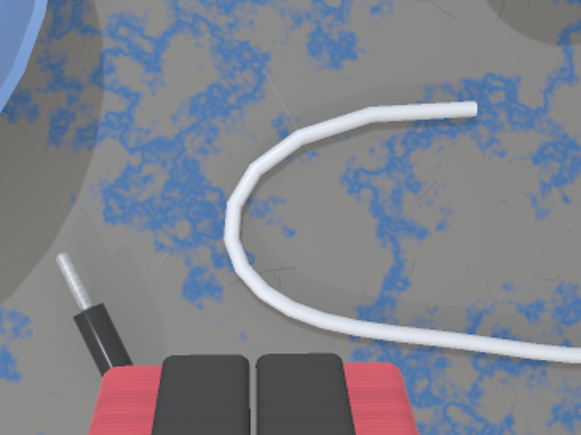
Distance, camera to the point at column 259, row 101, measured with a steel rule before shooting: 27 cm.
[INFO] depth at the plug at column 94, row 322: 24 cm
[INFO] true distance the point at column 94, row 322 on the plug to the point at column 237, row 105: 8 cm
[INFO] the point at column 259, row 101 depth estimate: 27 cm
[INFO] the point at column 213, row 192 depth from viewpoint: 26 cm
